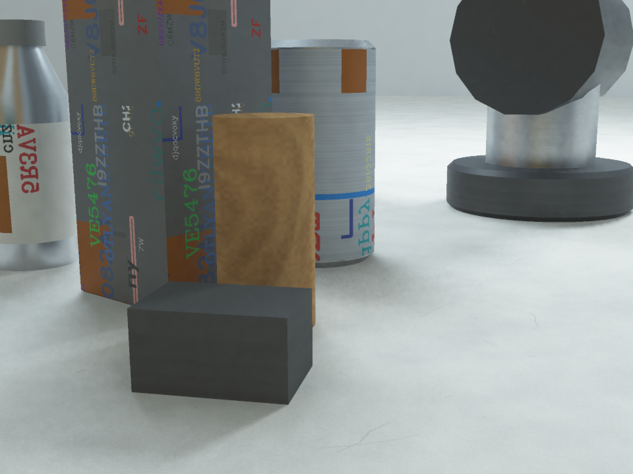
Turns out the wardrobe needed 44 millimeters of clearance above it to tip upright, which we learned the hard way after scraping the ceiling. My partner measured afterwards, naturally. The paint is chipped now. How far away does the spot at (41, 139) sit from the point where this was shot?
Its depth is about 437 millimeters.

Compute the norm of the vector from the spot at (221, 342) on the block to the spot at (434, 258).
Close to 228 millimeters.

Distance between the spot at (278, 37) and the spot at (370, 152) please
About 3213 millimeters, straight-line.

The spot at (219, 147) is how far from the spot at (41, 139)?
Straight line: 157 millimeters.

